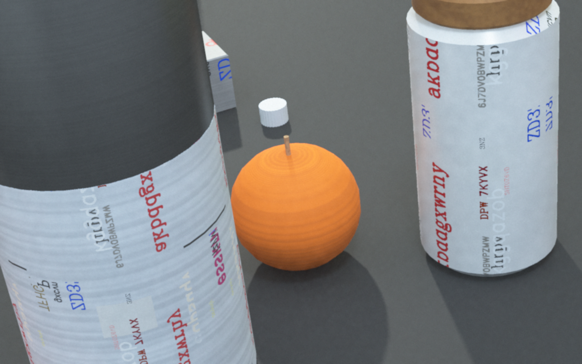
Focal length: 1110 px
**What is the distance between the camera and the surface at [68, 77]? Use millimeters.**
338 millimetres

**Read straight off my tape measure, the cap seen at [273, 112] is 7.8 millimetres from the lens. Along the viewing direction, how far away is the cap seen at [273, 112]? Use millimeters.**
It looks closer to 701 millimetres, so I'd double-check that 7.8 millimetres.

